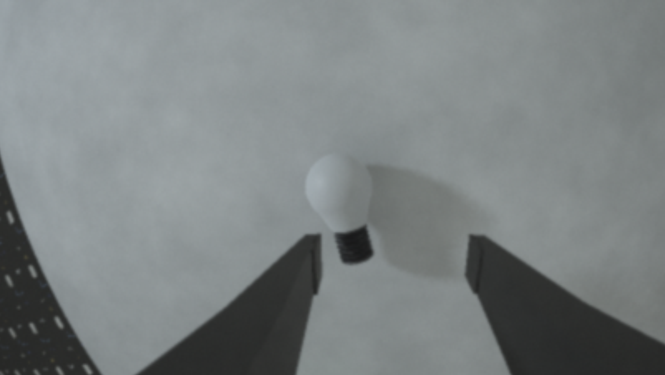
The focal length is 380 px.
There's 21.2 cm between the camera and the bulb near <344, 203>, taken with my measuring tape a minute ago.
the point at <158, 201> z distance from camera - 26.4 cm
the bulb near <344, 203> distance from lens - 21.2 cm
